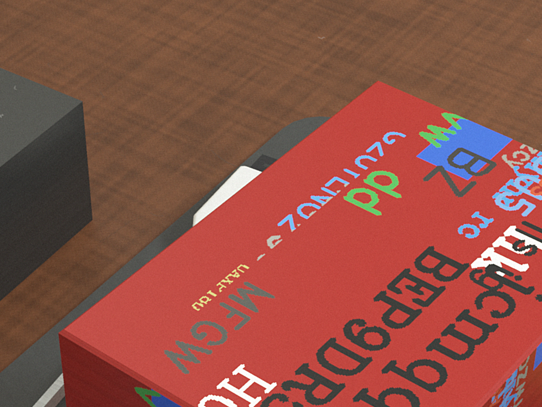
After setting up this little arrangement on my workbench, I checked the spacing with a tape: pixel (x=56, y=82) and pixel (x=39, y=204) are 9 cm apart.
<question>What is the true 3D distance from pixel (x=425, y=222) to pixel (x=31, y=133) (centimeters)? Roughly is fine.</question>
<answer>14 cm</answer>
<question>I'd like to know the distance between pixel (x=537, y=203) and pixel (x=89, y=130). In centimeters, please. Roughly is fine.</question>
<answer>21 cm</answer>
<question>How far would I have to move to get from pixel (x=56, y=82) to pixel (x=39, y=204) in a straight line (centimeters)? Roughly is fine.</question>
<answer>9 cm</answer>
